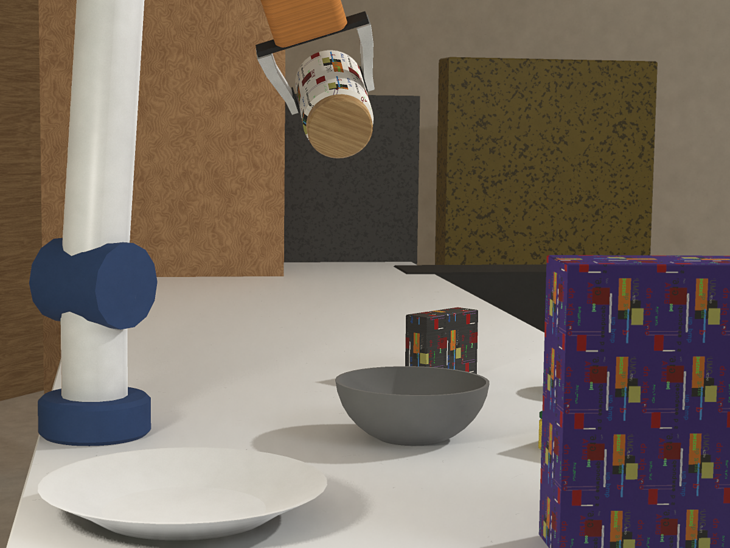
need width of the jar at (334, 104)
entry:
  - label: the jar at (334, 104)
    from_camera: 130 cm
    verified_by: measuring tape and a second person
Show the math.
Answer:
Depth ≈ 130.0 cm (given)
Opposite edges: (300, 110), (368, 97)
Apparent span = √((368 - 300)² + (110 - 97)²) = 69 px
Focal length ≈ 1370 px
True span = depth × apparent span / focal length = 130.0 × 69 / 1370 = 6.5 cm
